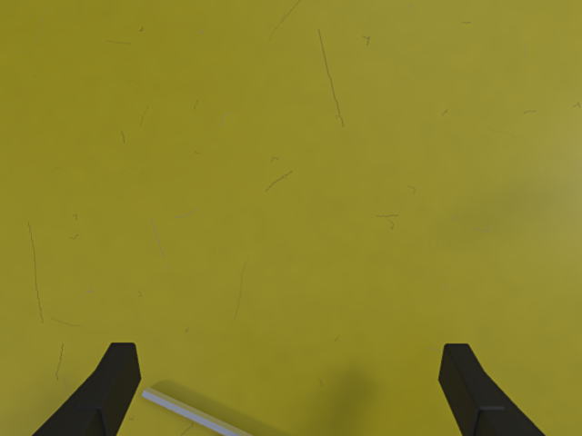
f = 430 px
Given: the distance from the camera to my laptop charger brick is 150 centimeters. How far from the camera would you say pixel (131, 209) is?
20.4 centimeters
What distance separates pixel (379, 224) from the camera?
18.5 centimeters
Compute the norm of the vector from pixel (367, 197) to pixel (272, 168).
4.6 centimeters
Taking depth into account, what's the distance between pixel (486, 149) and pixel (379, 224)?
5.6 centimeters
